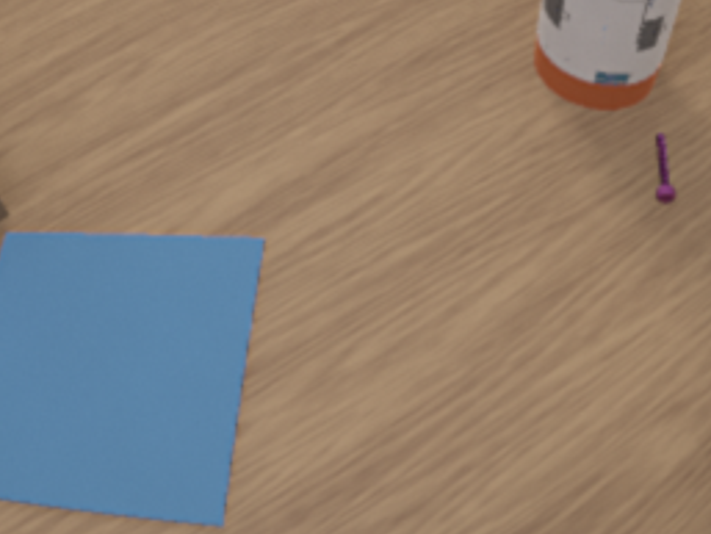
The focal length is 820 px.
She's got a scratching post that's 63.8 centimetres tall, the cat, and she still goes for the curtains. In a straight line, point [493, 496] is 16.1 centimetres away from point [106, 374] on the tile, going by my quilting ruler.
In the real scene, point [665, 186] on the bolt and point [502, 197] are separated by 7.4 centimetres, point to point.
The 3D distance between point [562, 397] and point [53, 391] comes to 20.5 centimetres.
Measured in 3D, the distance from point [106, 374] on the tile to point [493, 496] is 16.1 centimetres.
